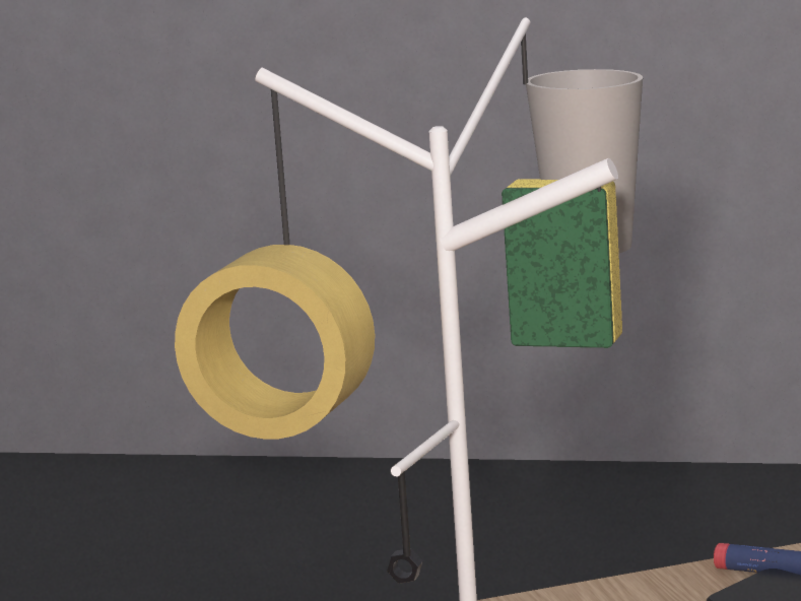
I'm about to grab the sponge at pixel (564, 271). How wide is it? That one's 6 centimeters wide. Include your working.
Actual size = 6.0 cm (as stated)
So the width is 6.0 cm.
